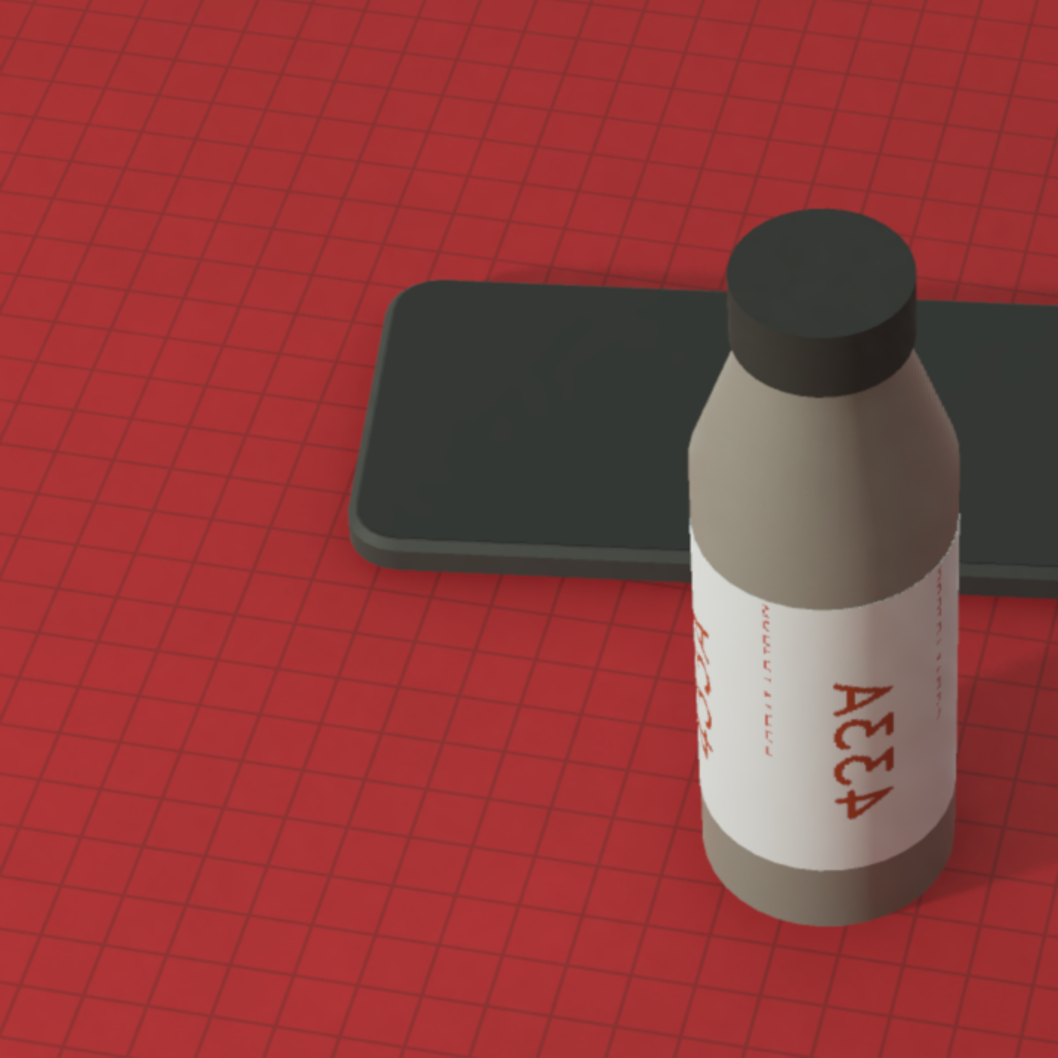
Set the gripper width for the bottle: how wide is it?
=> about 43 mm
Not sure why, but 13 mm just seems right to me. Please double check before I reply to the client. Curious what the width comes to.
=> about 43 mm
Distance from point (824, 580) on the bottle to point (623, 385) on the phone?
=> about 153 mm
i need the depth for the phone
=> about 967 mm
